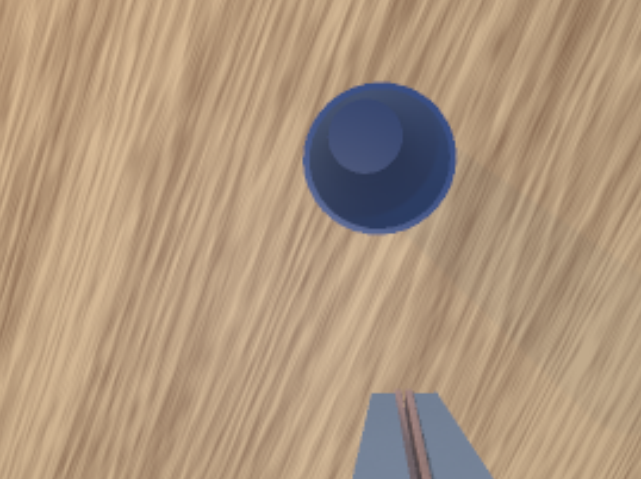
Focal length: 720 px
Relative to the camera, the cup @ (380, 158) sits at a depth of 16.8in.
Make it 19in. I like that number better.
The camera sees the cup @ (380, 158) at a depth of 16.8in.
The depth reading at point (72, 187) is 17.1in.
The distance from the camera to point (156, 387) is 18.4in.
